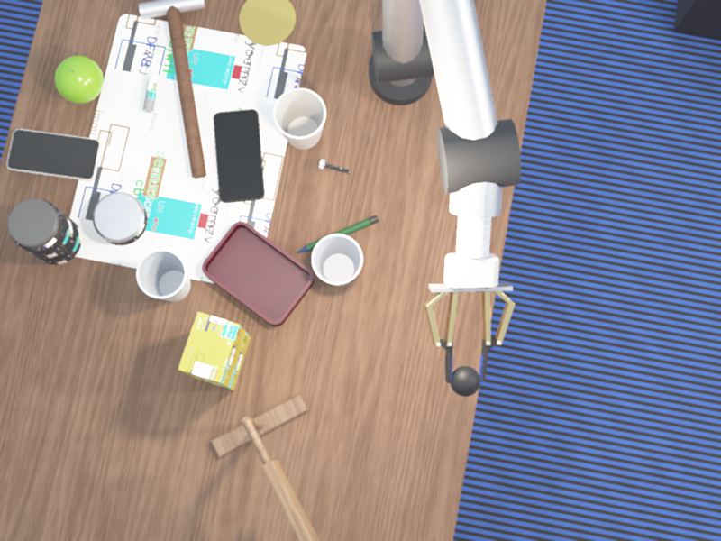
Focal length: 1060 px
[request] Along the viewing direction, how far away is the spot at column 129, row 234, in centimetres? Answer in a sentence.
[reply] The range from the camera to the spot at column 129, row 234 is 172 centimeters.
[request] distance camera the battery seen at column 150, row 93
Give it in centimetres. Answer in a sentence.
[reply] The battery seen at column 150, row 93 sits 178 centimeters from the camera.
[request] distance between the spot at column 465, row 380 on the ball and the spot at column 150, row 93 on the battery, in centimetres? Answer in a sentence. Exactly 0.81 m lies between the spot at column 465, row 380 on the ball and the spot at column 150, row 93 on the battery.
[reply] The direct distance between the spot at column 465, row 380 on the ball and the spot at column 150, row 93 on the battery works out to 81 centimeters.
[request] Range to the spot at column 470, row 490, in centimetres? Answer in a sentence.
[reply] The camera depth at the spot at column 470, row 490 is 260 centimeters.
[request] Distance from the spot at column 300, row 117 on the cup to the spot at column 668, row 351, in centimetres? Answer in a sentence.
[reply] Going straight from the spot at column 300, row 117 on the cup to the spot at column 668, row 351 covers 128 centimeters.
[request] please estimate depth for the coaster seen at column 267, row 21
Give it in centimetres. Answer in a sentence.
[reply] Along the camera's viewing axis, the coaster seen at column 267, row 21 is 189 centimeters out.
